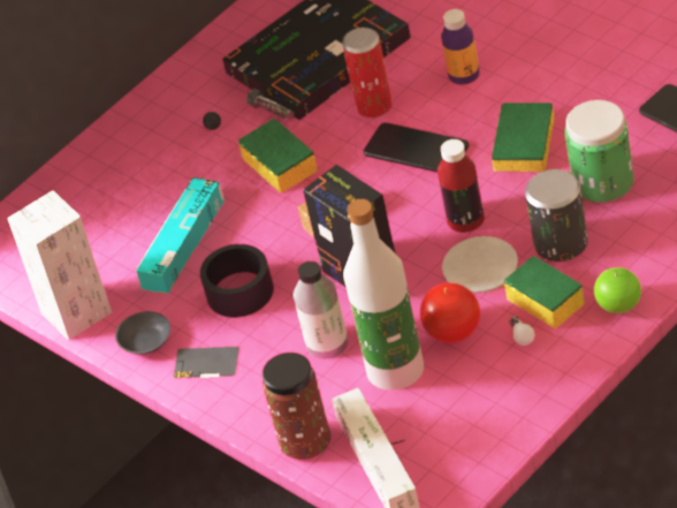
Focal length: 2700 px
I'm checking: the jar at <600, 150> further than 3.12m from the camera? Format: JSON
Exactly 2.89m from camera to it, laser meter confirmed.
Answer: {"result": false}
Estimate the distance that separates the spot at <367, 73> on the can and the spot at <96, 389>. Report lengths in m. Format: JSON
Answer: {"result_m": 0.6}
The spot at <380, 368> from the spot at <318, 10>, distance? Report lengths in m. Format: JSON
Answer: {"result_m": 0.6}
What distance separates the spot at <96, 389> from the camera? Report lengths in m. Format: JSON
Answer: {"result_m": 3.39}
